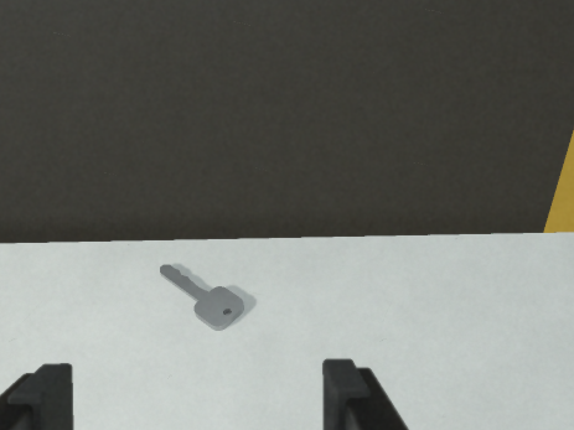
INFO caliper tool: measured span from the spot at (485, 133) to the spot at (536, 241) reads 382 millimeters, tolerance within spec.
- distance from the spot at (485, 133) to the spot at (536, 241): 382 millimeters
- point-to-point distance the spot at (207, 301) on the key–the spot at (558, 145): 577 millimeters
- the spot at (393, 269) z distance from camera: 409 millimeters
